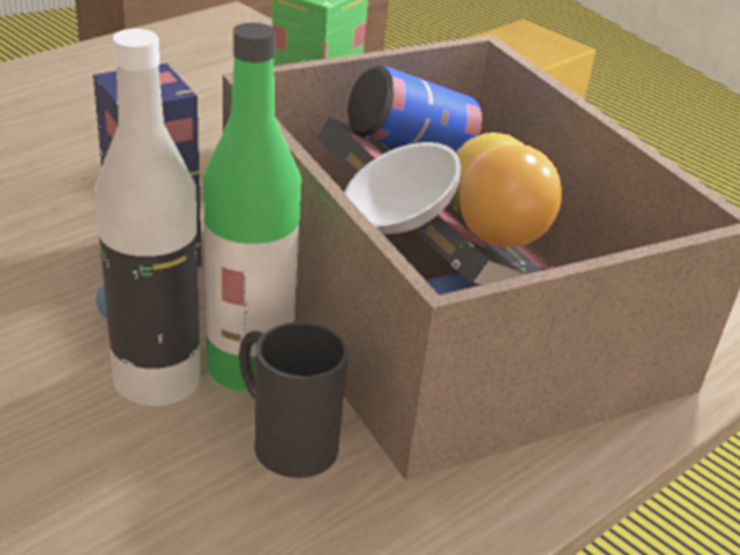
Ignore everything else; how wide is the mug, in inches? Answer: 2.6 inches
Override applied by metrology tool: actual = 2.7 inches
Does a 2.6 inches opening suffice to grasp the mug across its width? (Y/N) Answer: N
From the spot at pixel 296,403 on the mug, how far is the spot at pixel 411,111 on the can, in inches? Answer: 14 inches
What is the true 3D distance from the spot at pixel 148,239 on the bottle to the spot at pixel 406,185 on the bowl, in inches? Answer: 10.4 inches
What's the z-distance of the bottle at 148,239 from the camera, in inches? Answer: 31.6 inches
